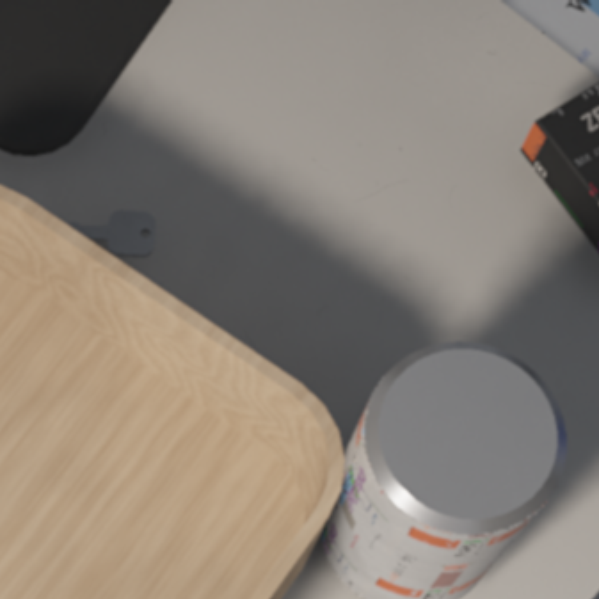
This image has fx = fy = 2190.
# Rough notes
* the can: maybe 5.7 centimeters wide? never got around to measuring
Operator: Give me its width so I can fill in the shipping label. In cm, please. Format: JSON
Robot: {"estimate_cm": 6.2}
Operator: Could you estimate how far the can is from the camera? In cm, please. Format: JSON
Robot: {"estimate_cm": 70.4}
